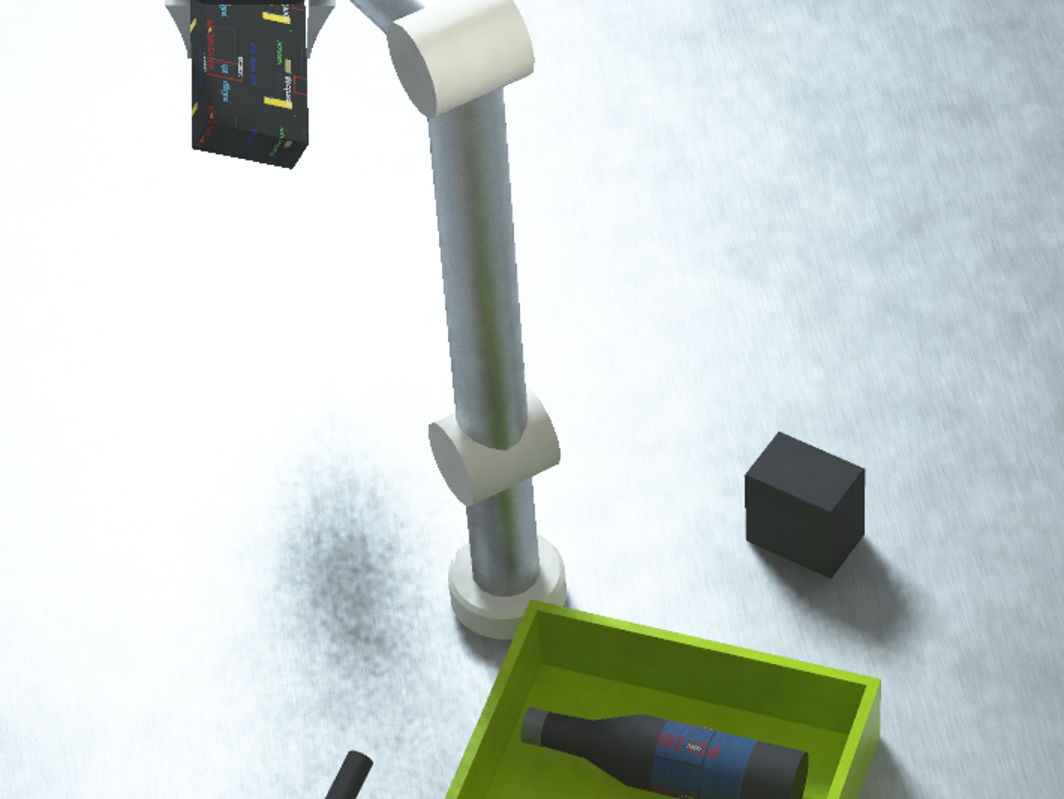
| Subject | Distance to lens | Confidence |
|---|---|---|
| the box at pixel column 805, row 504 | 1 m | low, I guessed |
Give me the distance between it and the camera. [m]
Seen from the camera, the box at pixel column 805, row 504 lies at a depth of 3.43 m.
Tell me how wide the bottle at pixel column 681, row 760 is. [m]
In reality, the bottle at pixel column 681, row 760 is 0.06 m wide.
